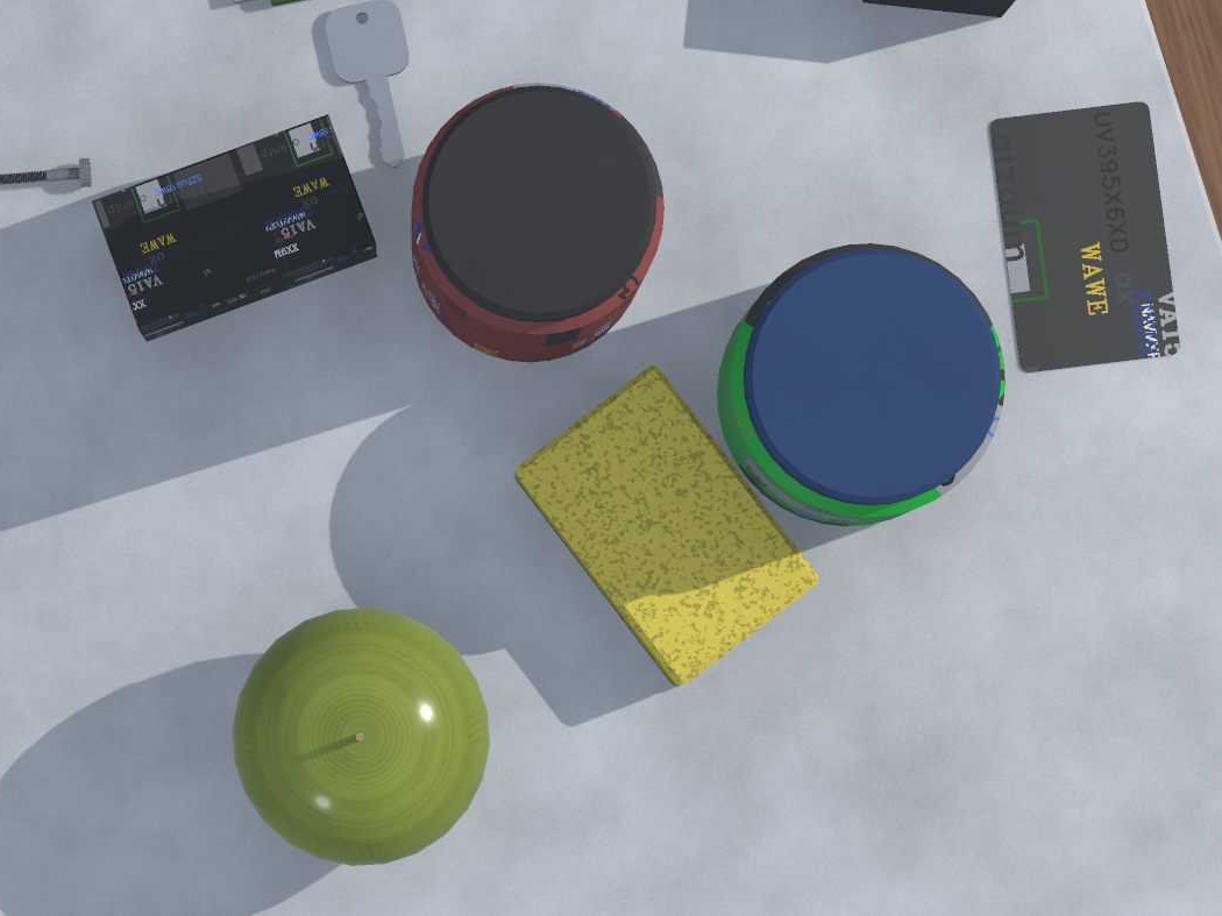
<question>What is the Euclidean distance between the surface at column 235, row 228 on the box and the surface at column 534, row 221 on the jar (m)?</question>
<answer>~0.13 m.</answer>
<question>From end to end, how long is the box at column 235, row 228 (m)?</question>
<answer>~0.08 m.</answer>
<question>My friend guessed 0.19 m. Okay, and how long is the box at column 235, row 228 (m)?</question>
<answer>~0.08 m.</answer>
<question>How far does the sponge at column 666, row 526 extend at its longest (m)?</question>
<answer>~0.09 m.</answer>
